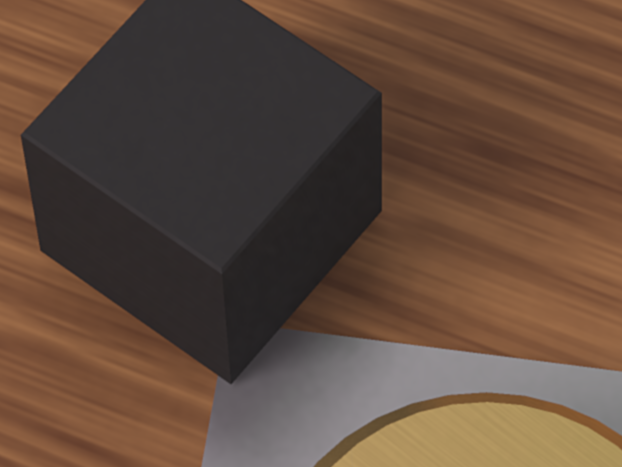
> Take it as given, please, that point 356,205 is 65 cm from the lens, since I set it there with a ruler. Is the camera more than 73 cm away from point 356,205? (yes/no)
No
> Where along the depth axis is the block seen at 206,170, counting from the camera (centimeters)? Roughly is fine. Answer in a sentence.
It's 62 cm away.
